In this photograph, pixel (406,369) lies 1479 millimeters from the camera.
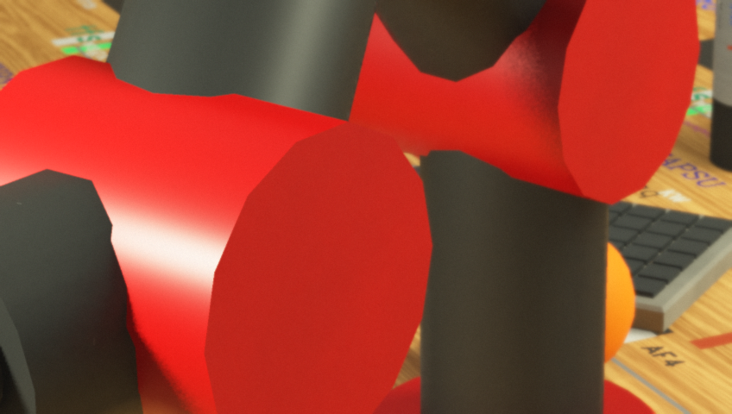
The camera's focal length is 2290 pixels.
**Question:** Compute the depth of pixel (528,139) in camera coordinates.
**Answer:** 1147 millimeters.

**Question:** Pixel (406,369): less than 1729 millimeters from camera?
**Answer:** Yes.

